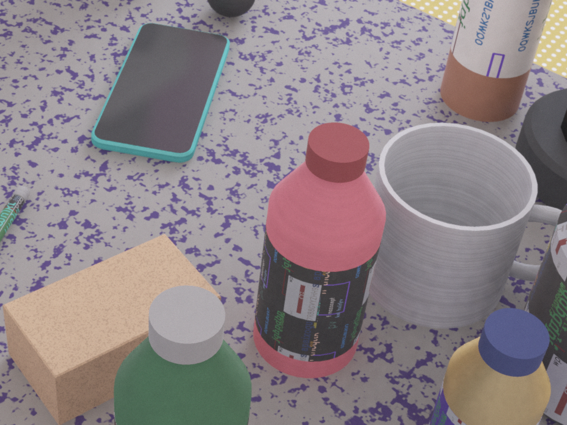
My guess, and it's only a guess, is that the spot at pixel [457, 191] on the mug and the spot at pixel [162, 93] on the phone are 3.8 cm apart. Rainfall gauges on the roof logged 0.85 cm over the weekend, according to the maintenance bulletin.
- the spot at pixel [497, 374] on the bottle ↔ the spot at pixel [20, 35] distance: 47.7 cm
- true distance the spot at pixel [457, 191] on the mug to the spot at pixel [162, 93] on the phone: 22.2 cm
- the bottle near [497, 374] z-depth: 49.2 cm
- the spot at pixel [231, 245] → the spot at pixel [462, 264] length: 15 cm
